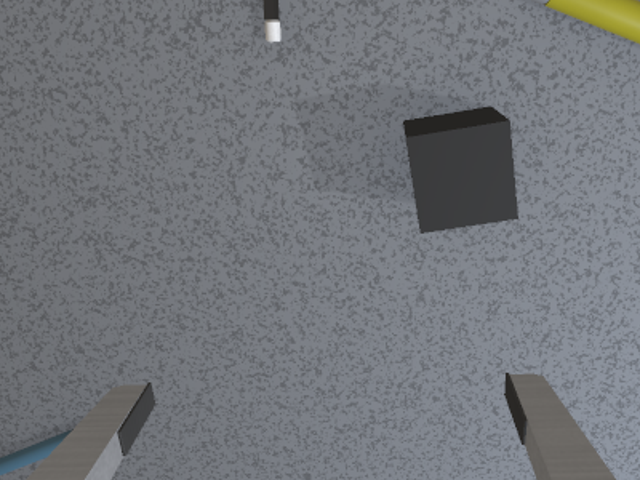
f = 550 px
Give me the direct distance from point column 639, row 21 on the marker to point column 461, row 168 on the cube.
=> 10.3 cm.
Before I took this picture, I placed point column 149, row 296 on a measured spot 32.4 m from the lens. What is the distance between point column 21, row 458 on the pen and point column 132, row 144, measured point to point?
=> 21.7 cm.
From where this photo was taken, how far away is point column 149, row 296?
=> I think there's been a mix-up: it looks like 32.4 cm, not 32.4 m.
